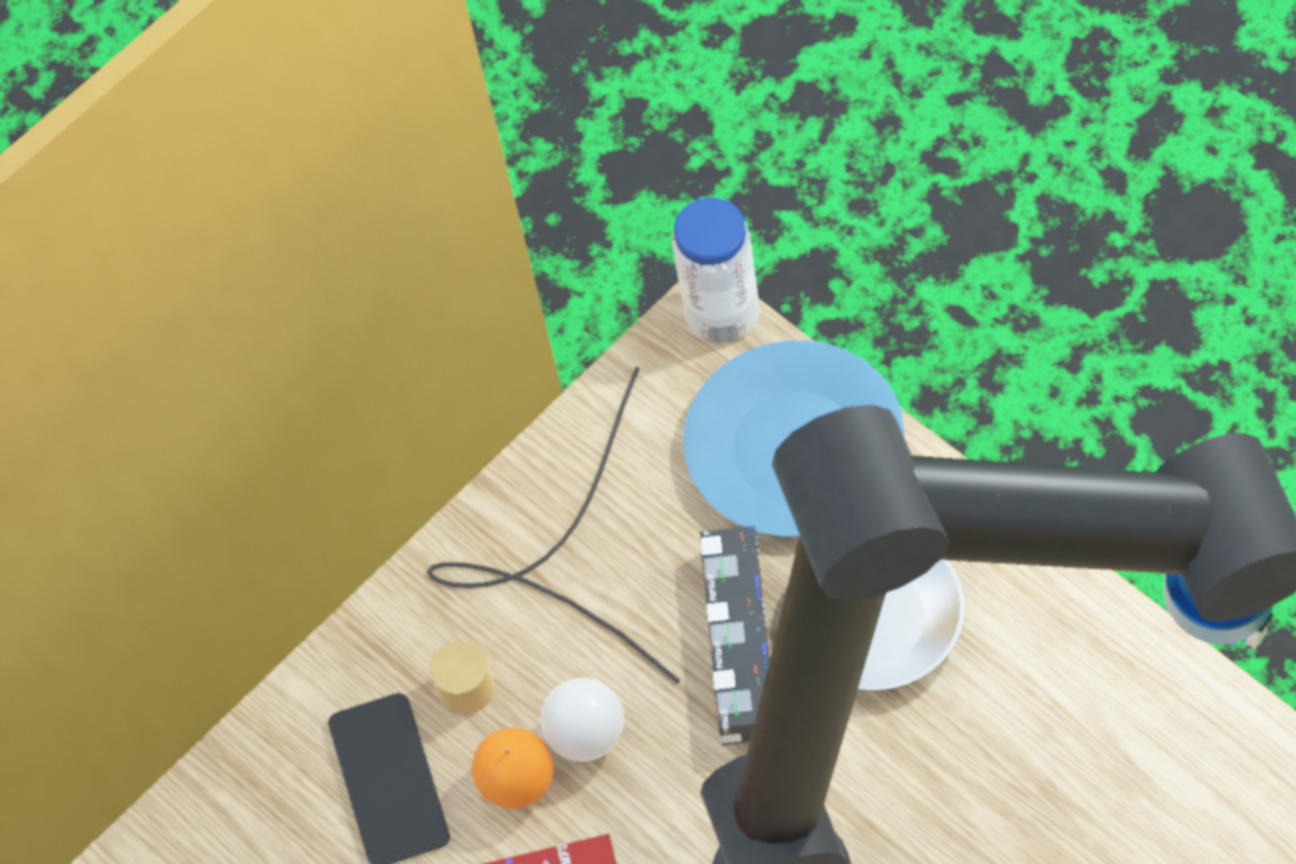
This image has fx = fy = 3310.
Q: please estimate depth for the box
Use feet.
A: Estimated at 9 ft.
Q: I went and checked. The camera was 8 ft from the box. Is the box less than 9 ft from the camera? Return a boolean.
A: True
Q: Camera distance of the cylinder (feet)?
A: It's 8 ft away.
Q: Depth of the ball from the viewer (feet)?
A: That's 8 ft.
